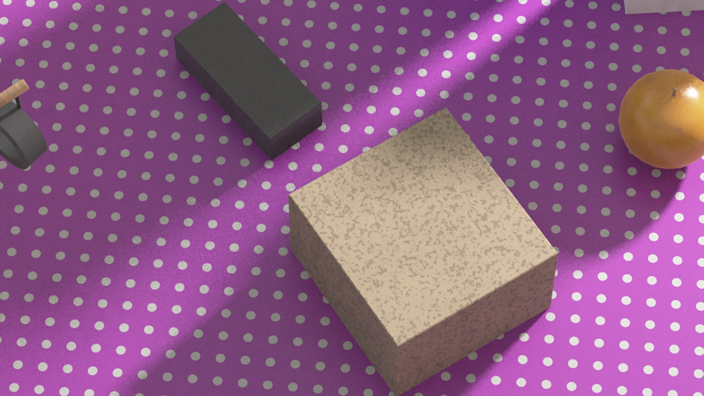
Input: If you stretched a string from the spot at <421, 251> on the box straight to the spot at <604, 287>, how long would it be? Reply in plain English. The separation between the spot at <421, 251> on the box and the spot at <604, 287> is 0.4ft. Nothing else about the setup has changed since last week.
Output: I get 0.4ft.
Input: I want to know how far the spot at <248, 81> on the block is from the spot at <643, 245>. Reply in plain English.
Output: It comes to 0.8ft.
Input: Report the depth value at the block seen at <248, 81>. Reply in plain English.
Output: 5.1ft from the camera.
